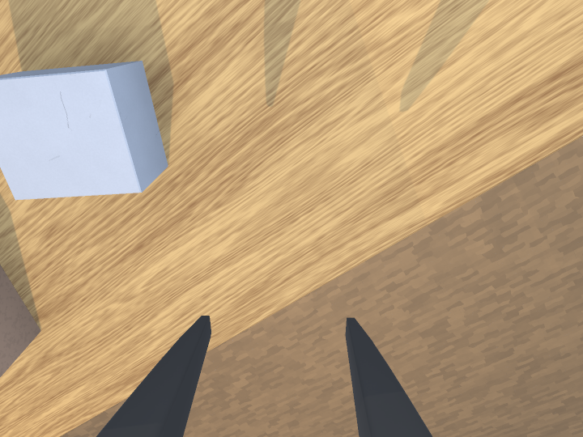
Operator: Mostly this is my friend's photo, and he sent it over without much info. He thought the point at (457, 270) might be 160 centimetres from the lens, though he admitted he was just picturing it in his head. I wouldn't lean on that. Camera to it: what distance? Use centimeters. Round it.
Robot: 129 centimetres
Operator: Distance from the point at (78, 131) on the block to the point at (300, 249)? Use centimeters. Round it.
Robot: 14 centimetres
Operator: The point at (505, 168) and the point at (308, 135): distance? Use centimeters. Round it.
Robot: 12 centimetres
